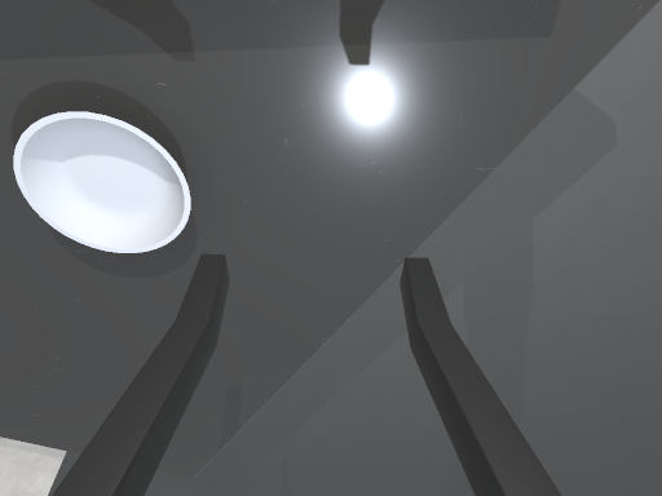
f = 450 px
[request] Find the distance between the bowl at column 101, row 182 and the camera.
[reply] 22.7 cm from the camera.
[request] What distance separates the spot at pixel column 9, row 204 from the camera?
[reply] I'd estimate 23.9 cm.
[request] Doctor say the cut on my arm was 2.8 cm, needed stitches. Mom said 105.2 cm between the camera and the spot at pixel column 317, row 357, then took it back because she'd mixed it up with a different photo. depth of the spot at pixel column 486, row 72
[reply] Looks like 20 cm.
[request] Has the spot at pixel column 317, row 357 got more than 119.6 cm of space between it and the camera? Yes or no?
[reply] yes
